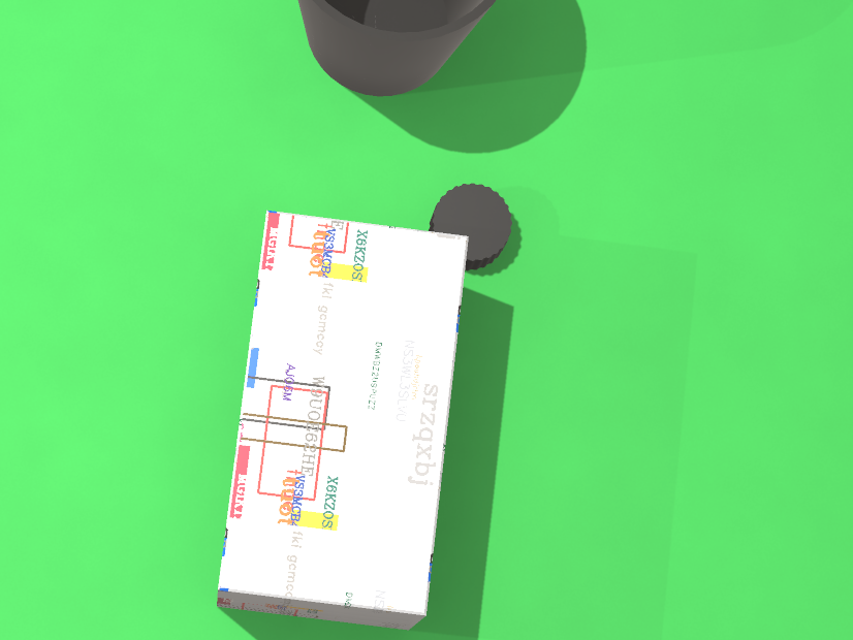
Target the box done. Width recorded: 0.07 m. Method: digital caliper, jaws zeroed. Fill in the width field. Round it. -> 0.07 m
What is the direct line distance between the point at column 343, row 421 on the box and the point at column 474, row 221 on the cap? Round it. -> Approx. 0.11 m
